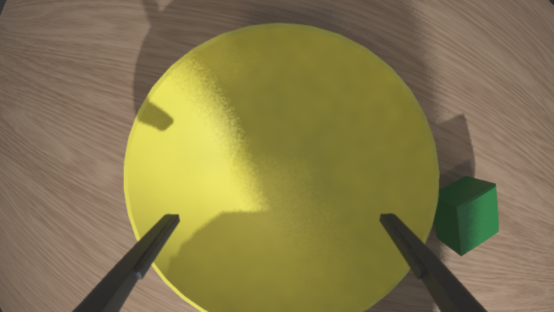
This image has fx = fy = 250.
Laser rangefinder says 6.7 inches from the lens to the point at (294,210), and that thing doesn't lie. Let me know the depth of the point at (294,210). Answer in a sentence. The camera is separated from the point at (294,210) by 6.7 inches.
